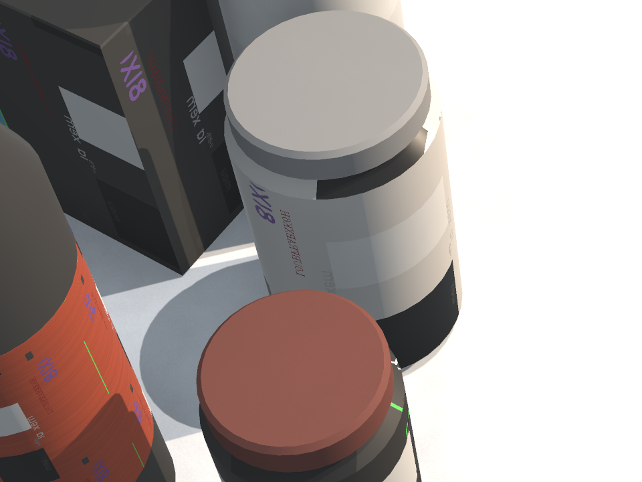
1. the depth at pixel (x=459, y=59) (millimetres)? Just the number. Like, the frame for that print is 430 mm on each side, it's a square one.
729
